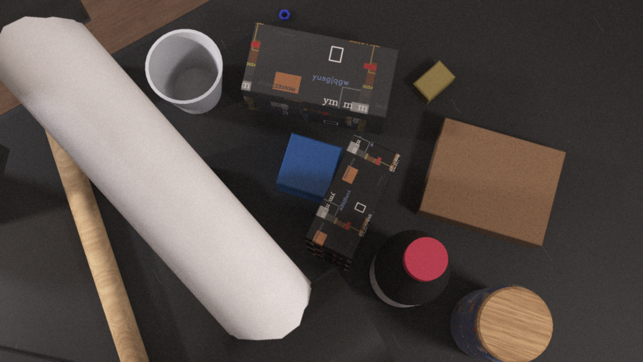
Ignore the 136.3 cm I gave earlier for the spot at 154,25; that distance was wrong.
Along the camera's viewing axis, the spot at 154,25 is 167.2 cm out.
